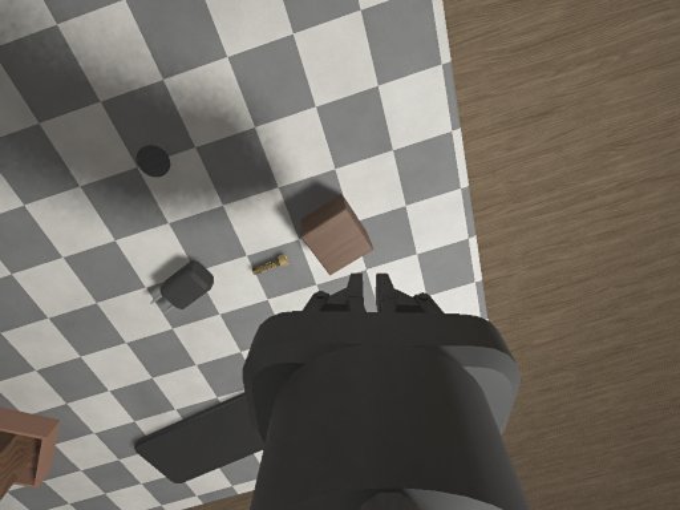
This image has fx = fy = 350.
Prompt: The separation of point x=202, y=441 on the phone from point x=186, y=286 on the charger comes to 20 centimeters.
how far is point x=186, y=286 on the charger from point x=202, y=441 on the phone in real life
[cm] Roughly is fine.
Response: 20 centimeters

